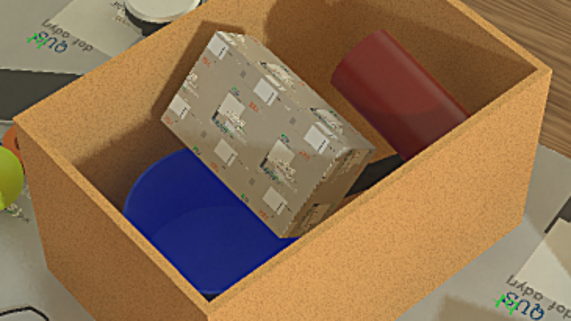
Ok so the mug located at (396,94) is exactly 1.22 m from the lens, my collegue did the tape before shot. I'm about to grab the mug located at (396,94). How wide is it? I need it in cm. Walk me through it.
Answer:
Distance ≈ 122.0 cm (from the question)
Edges: (369, 125), (424, 69)
Size in the image = √((424 − 369)² + (125 − 69)²) = 78 px
Focal length ≈ 1430 px
Real size = distance × size in the image ÷ focal length = 122.0 × 78 ÷ 1430 = 6.7 cm
